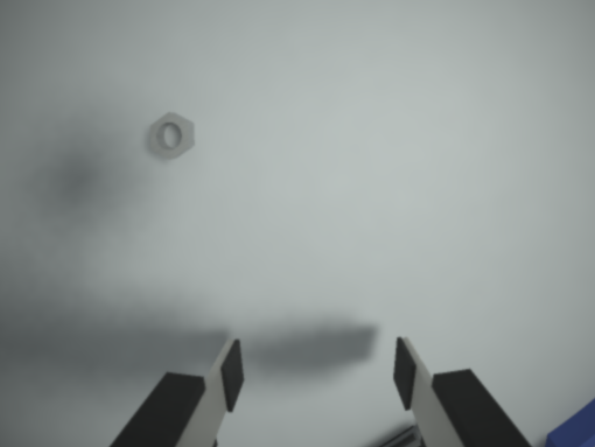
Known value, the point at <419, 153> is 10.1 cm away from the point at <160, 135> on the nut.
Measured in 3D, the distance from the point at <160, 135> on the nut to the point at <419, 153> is 10.1 cm.
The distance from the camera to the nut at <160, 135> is 11.3 cm.
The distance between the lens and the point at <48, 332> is 14.3 cm.
